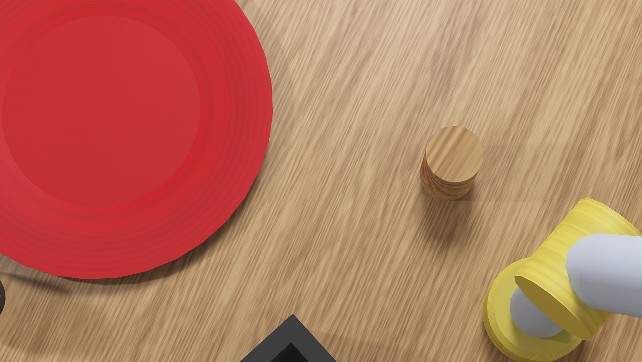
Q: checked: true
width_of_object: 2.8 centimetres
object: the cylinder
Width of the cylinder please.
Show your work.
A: Physical span ≈ 2.8 cm (given)
There's nothing to calculate: the width is 2.8 cm.
